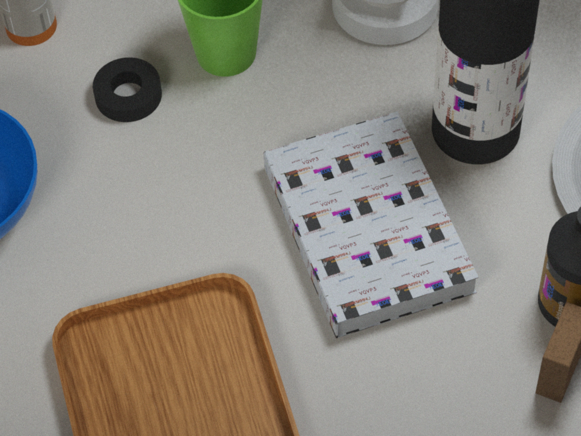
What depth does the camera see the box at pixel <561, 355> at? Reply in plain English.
1.4 meters, roughly.
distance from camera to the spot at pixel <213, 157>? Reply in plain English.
Roughly 1.6 meters.
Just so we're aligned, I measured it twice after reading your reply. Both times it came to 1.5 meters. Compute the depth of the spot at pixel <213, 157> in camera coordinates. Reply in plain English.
Using the given value, 1.5 meters.
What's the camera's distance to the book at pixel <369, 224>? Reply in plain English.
Depth: 1.4 meters.
